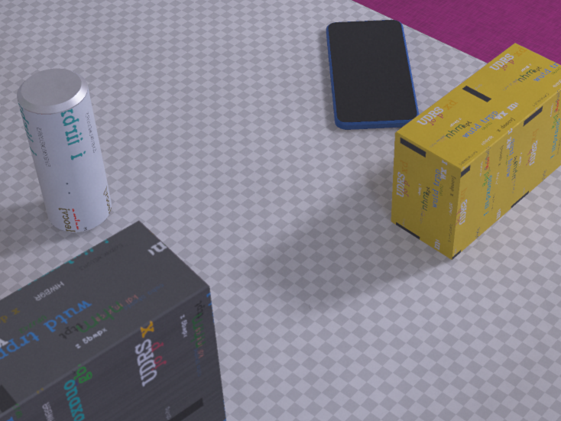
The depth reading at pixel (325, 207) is 92.5 centimetres.
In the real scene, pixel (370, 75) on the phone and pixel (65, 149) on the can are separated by 32.1 centimetres, point to point.
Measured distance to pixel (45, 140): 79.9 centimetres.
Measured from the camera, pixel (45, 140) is 79.9 centimetres away.
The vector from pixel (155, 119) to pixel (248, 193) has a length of 12.6 centimetres.
